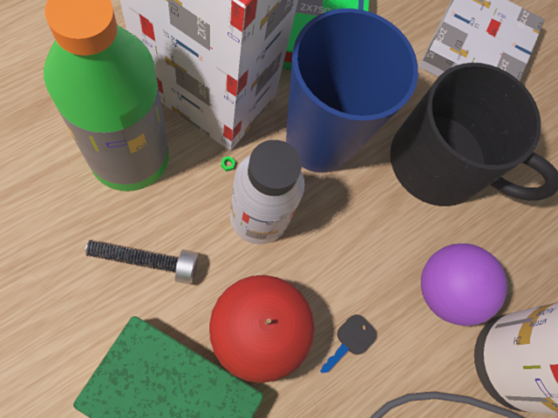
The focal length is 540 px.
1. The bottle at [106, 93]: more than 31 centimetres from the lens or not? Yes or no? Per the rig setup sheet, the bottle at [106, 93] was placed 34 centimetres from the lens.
Yes
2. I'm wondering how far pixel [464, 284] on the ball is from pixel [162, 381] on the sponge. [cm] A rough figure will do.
25 centimetres
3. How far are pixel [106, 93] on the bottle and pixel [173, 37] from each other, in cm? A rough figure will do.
8 centimetres
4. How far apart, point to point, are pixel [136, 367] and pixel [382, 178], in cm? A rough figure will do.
28 centimetres
